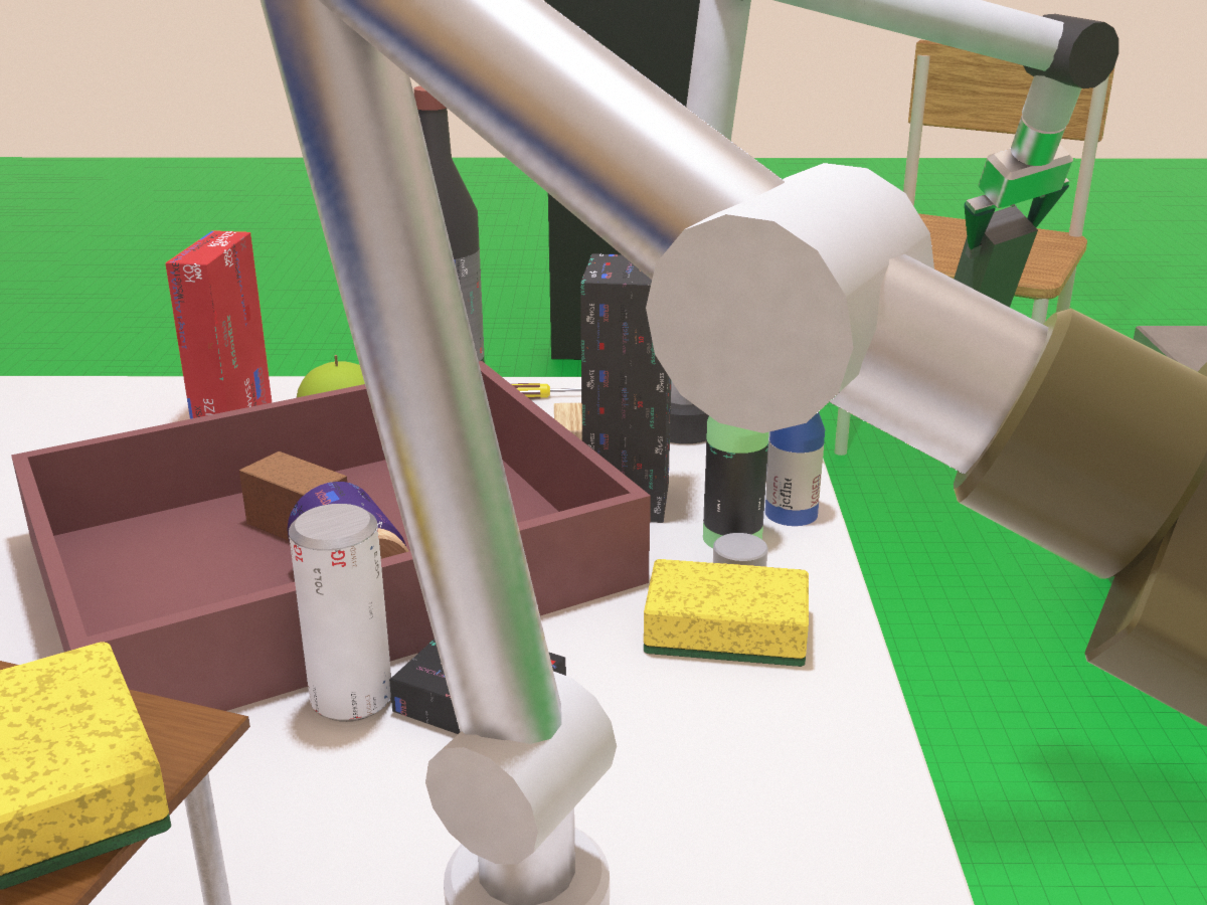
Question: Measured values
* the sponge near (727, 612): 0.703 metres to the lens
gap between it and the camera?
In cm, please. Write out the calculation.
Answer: Depth ≈ 70.3 cm, as given
So the depth is 70.3 cm.
